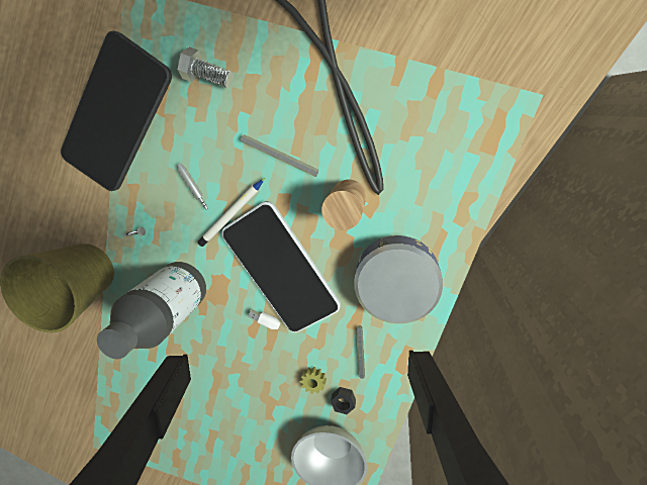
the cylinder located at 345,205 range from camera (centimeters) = 34
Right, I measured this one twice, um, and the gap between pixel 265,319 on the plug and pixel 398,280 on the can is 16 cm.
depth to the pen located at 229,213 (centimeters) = 41
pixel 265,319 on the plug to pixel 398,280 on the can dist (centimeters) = 16
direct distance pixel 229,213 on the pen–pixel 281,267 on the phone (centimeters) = 8
